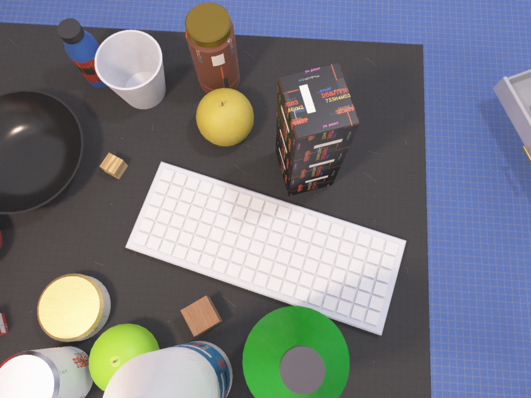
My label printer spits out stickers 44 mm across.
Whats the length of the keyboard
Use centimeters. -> It's 35.5 centimeters long.
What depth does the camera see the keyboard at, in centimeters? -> 62.3 centimeters from the camera.
